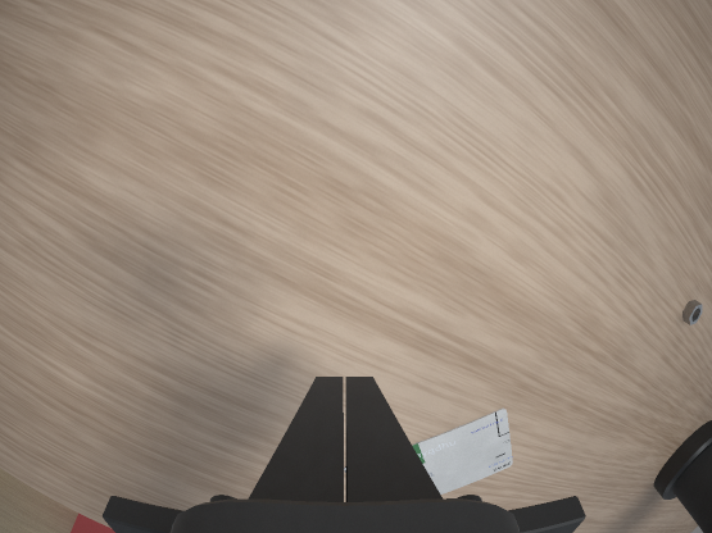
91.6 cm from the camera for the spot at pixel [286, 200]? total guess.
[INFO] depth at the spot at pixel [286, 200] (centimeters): 12.8
